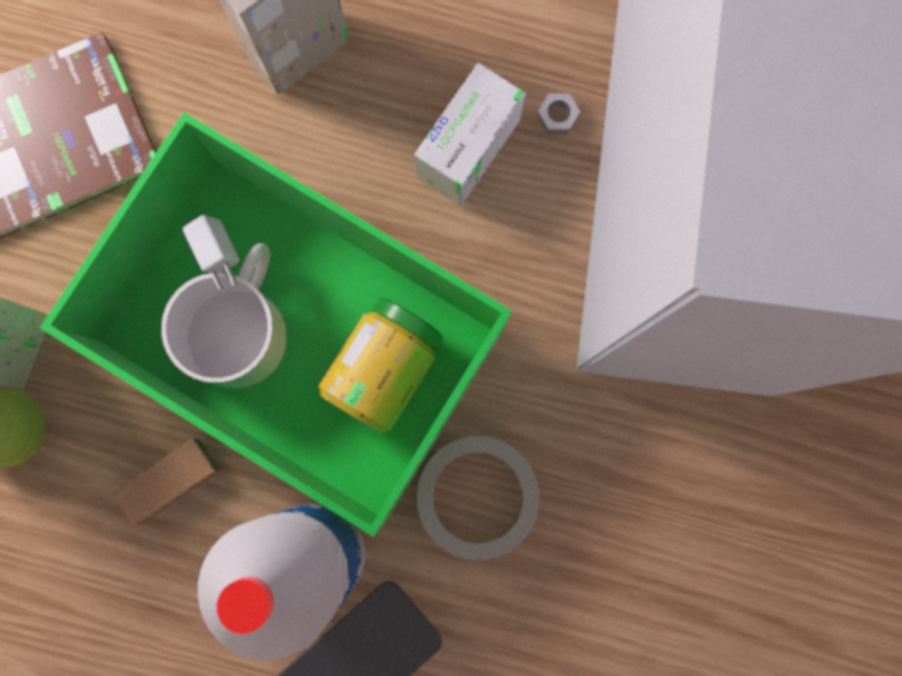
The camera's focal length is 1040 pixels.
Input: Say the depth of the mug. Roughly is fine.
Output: ~91 centimetres
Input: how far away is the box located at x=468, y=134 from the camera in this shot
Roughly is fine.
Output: ~86 centimetres
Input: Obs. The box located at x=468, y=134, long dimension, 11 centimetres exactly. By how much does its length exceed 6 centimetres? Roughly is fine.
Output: 5 centimetres
